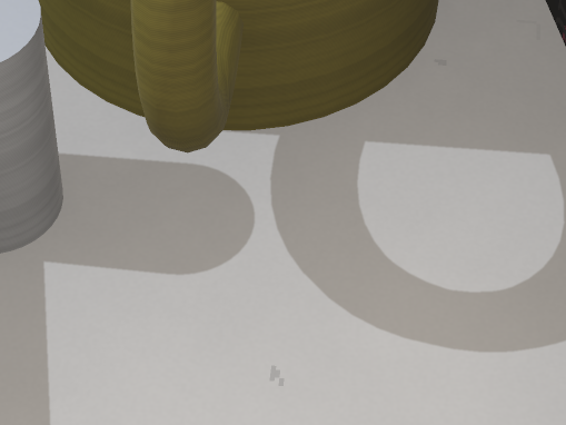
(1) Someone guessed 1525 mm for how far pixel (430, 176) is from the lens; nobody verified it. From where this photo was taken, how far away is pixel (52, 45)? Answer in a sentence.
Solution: The range from the camera to pixel (52, 45) is 259 mm.
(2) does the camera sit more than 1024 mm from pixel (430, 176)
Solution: Nope
